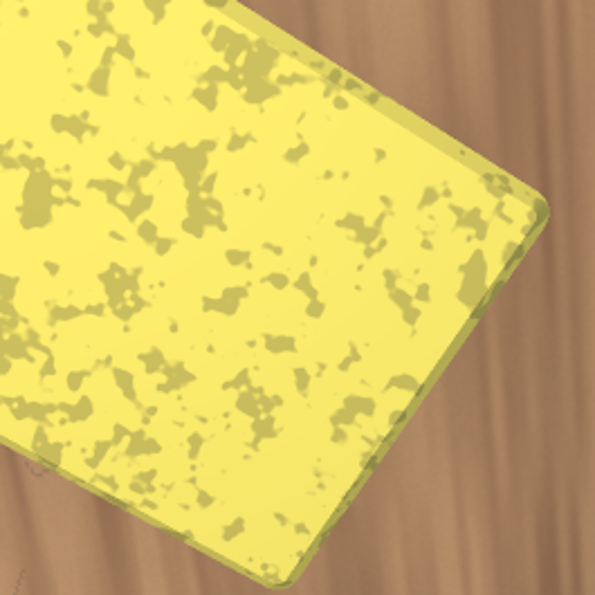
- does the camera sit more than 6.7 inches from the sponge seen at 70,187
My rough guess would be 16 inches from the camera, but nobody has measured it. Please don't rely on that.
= No.
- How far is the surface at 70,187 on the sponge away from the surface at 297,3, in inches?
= 1.8
